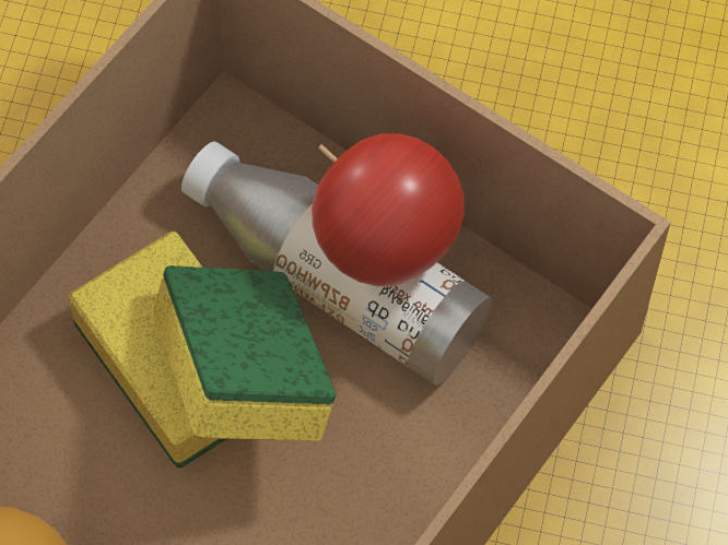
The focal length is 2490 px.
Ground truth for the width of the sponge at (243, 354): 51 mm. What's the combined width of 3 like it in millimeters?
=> 153 mm
